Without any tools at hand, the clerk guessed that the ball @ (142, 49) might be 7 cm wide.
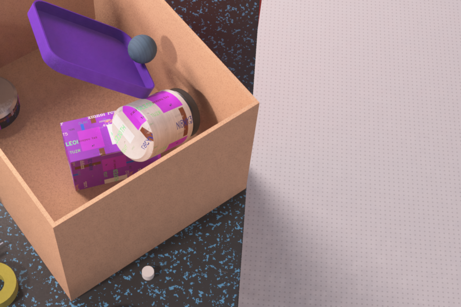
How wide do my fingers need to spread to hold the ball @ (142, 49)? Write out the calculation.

Depth ≈ 116.2 cm
Edges: (128, 49), (156, 49)
Size in the image = 156 - 128 = 28 px
Focal length ≈ 860 px
True size = depth · size in the image / focal length = 116.2 · 28 / 860 = 3.8 cm
